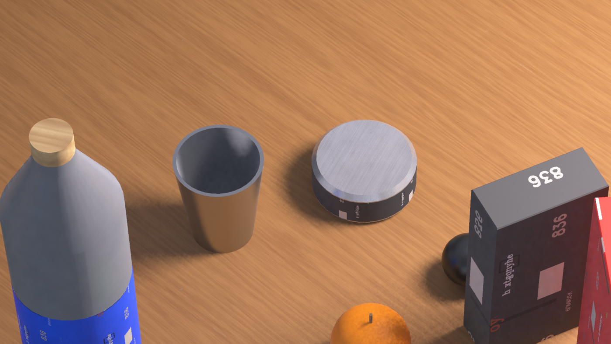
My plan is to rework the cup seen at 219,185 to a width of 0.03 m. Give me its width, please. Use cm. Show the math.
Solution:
Distance ≈ 199.7 cm
Endpoints: (177, 182), (258, 194)
Size in pixels = √((258 - 177)² + (194 - 182)²) = 82 px
Focal length ≈ 2570 px
True size = distance · size in pixels / focal length = 199.7 · 82 / 2570 = 6.4 cm
